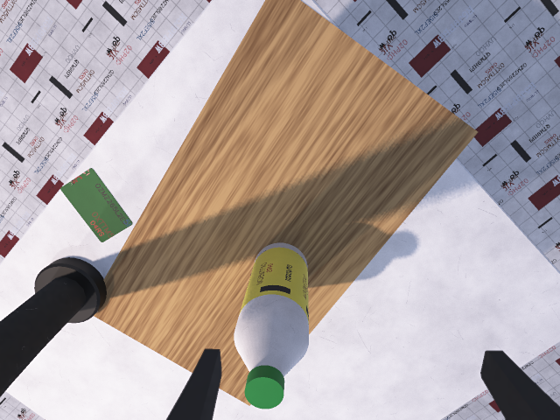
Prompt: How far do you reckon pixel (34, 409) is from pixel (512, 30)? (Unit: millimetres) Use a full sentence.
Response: The distance from pixel (34, 409) to pixel (512, 30) is 1310 millimeters.

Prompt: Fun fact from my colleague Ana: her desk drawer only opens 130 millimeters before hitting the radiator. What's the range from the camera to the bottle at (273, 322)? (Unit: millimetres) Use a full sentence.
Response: Seen from the camera, the bottle at (273, 322) lies at a depth of 327 millimeters.

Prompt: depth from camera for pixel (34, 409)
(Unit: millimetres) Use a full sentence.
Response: The camera is separated from pixel (34, 409) by 593 millimeters.

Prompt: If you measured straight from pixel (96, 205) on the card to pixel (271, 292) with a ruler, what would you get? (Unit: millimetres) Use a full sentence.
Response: The direct distance between pixel (96, 205) on the card and pixel (271, 292) works out to 270 millimeters.

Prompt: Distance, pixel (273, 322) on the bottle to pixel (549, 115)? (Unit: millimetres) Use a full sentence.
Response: The segment joining pixel (273, 322) on the bottle and pixel (549, 115) has a length of 1081 millimeters.

